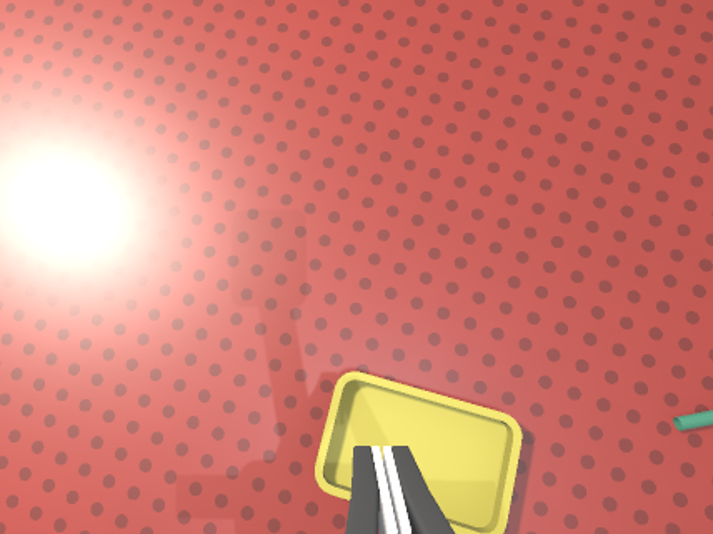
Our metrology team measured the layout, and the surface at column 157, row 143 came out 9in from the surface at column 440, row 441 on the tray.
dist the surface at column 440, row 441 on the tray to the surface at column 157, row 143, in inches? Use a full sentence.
Measured point to point, the surface at column 440, row 441 on the tray and the surface at column 157, row 143 are 9in apart.
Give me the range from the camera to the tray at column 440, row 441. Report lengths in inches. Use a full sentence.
The tray at column 440, row 441 sits 11.4in from the camera.
